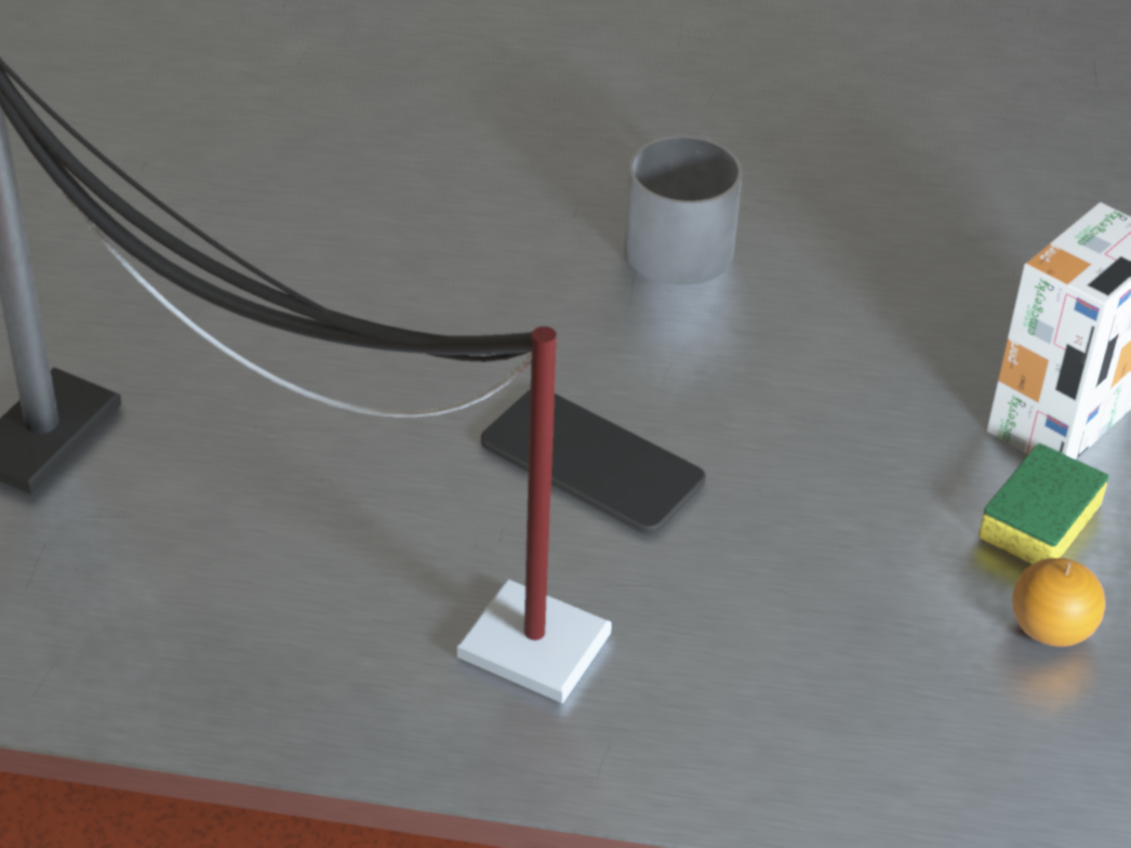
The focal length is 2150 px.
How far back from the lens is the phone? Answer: 1.6 m
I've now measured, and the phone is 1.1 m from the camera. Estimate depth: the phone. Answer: 1.1 m
